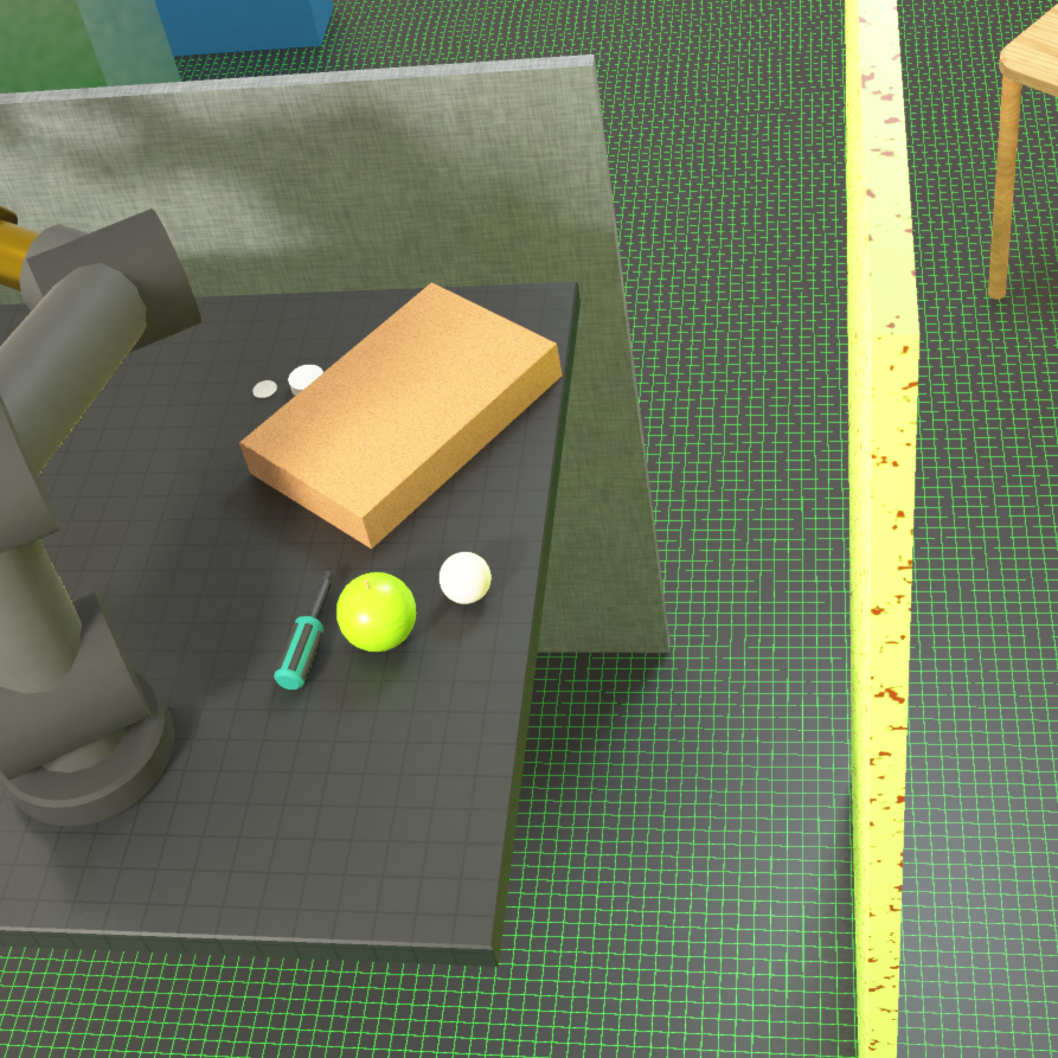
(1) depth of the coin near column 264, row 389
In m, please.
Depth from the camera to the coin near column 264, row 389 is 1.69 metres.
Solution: 1.69
